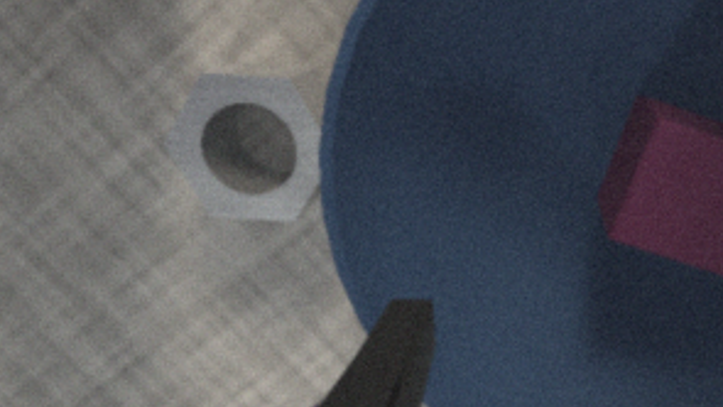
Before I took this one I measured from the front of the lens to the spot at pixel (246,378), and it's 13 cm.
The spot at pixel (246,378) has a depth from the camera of 13 cm.
